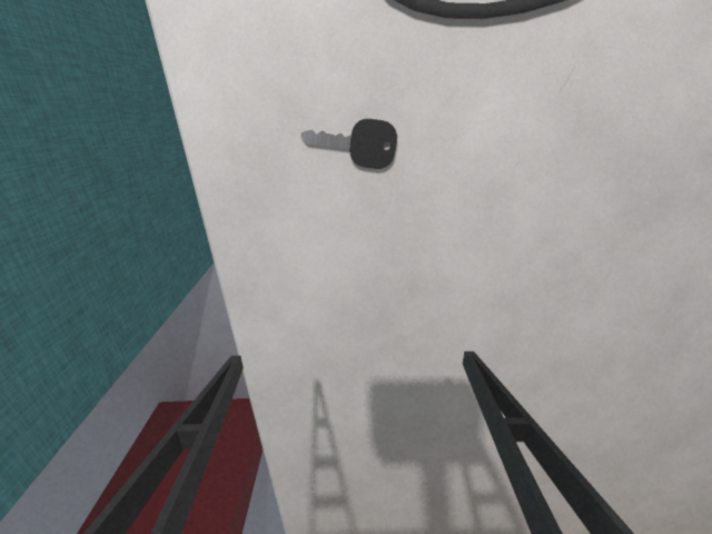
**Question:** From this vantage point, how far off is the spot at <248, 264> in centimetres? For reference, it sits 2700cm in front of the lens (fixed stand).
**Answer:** 2700cm can't be right. It looks like about 20cm.

